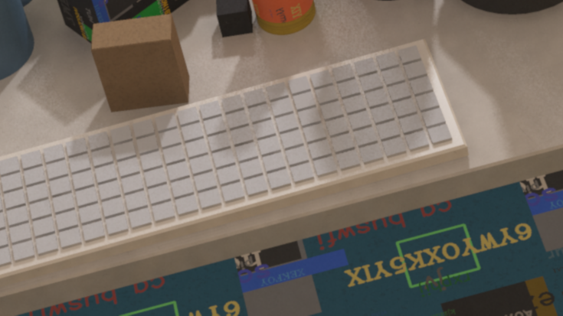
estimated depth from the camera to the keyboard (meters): 1.71
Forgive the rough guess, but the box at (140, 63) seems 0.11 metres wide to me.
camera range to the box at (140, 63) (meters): 1.76
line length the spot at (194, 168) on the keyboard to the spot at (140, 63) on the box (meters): 0.11
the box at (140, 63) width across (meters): 0.07
